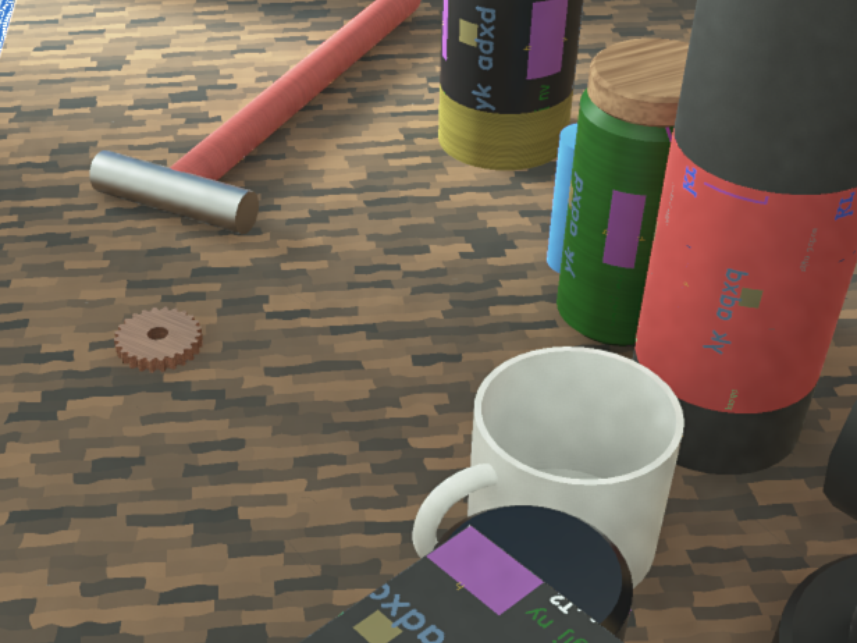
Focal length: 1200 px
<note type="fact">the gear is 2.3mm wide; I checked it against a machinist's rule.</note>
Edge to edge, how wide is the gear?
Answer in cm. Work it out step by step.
2.3mm can't be right, so I'll go by the picture.
Depth ≈ 65.3 cm
Edge pixels: (116, 345), (200, 333)
Size in the image = √((200 − 116)² + (345 − 333)²) = 85 px
Actual size = depth × size in the image / focal length = 65.3 × 85 / 1200 = 4.6 cm
